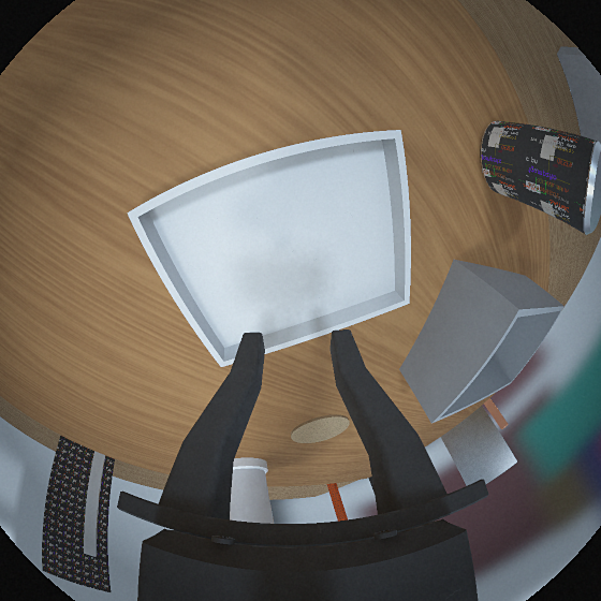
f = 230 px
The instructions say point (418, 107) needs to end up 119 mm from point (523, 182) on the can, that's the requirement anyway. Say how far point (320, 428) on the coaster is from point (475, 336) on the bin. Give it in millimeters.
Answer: In the real scene, point (320, 428) on the coaster and point (475, 336) on the bin are separated by 256 mm, point to point.
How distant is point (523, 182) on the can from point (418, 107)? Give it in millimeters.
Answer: The segment joining point (523, 182) on the can and point (418, 107) has a length of 99 mm.
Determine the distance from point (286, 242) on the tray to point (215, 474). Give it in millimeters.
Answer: The straight-line distance between point (286, 242) on the tray and point (215, 474) is 134 mm.
